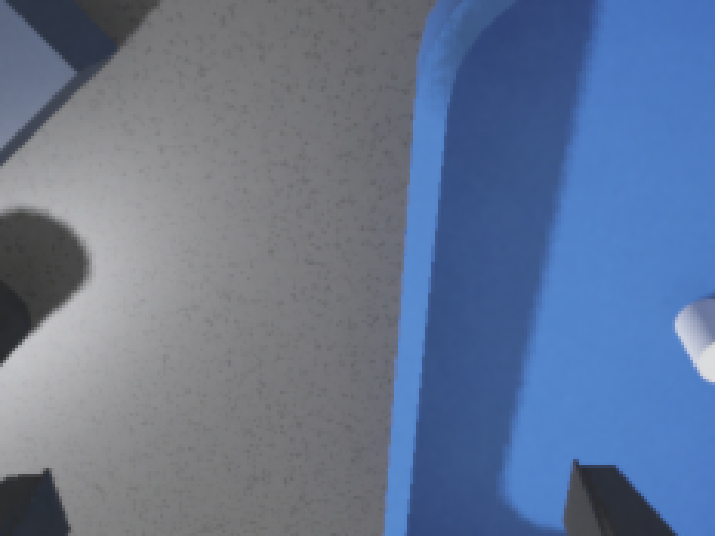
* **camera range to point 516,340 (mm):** 197
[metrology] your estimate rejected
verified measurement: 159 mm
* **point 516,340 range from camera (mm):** 159
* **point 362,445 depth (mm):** 188
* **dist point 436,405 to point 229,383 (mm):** 58
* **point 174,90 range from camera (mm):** 136
